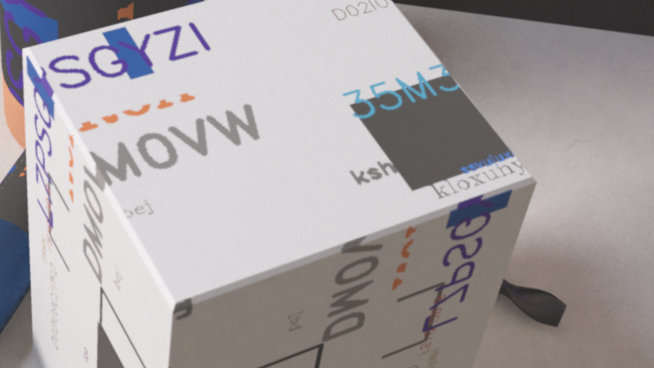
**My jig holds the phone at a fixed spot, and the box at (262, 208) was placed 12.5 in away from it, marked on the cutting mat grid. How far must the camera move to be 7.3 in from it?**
5.2 in

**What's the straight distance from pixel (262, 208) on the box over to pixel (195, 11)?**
2.5 in

